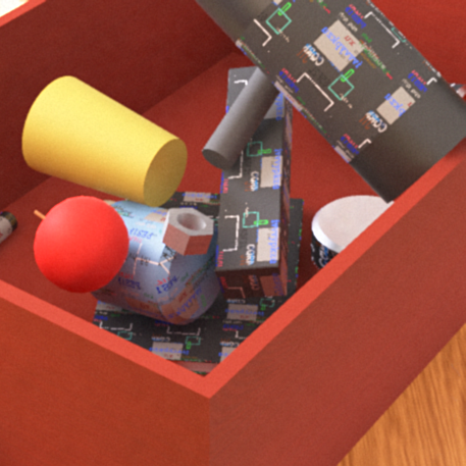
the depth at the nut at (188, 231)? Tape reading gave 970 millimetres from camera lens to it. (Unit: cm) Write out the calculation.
Depth: about 97.0 cm (given)
Answer: 97.0 cm
